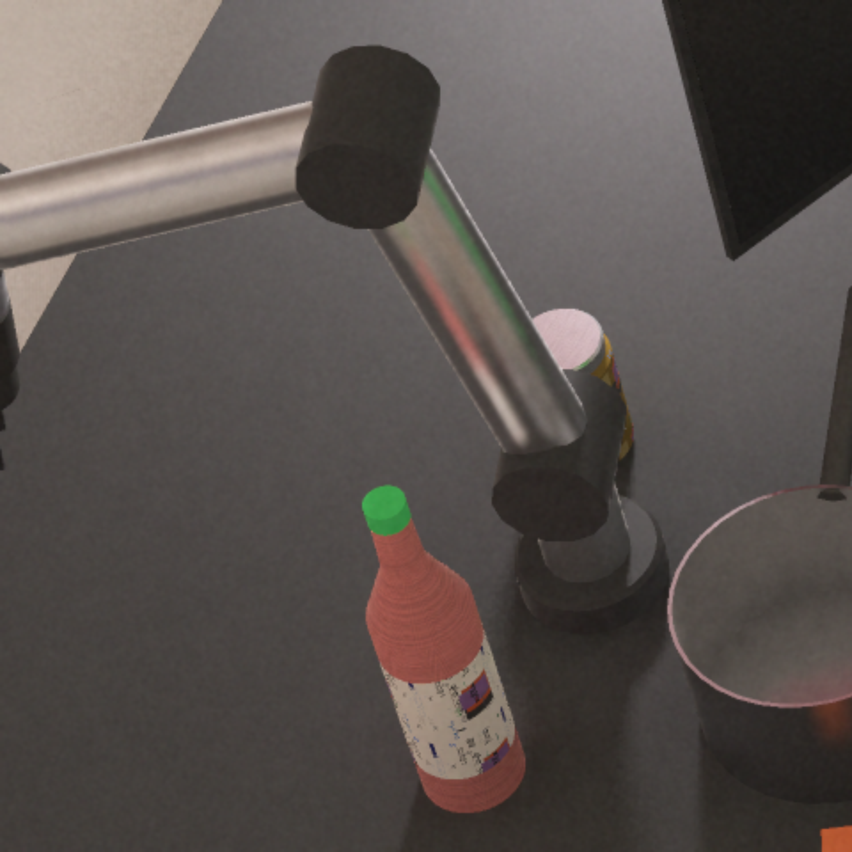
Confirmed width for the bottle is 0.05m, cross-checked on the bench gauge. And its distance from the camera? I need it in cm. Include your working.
Real span = 5.0 cm (from the question)
Opposite edges: (382, 665), (483, 631)
Span in the image = sqrt((483 - 382)^2 + (665 - 631)^2) = 107 px
Focal length ≈ 5670 px
Depth = focal length * real span / span in the image = 5670 * 5.0 / 107 = 265.0 cm
